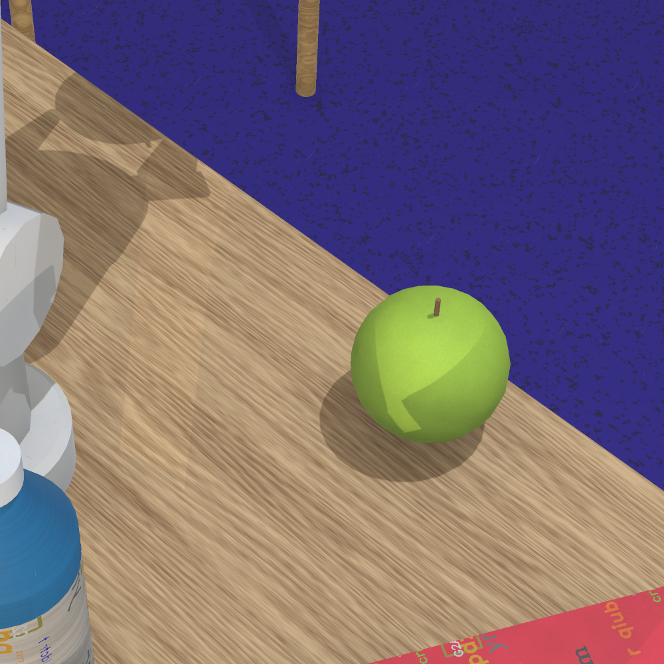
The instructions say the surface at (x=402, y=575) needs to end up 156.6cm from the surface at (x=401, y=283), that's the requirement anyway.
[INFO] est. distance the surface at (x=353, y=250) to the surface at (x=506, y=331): 23.1cm
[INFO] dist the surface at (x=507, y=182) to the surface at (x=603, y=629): 162.9cm
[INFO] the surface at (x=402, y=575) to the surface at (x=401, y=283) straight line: 142.9cm
